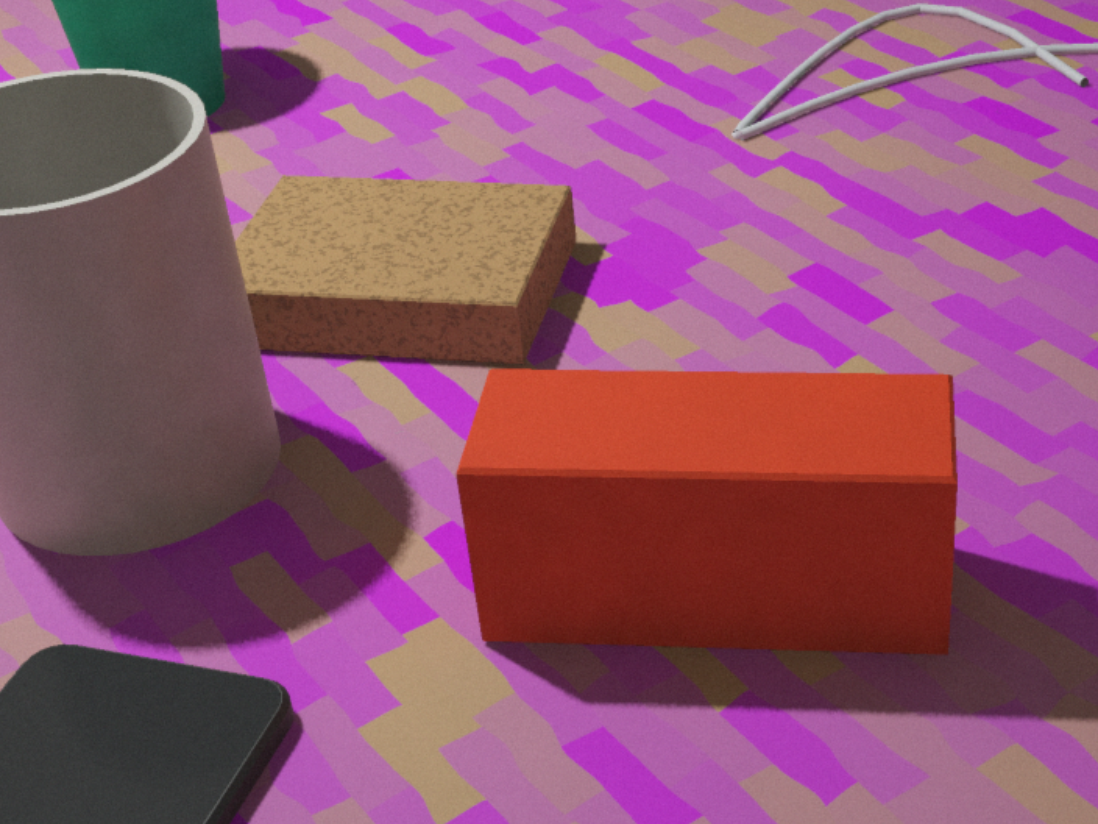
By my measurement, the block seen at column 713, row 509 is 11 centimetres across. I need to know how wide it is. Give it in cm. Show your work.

True span ≈ 11.0 cm, as given
No estimate is needed, so the answer is 11.0 cm.
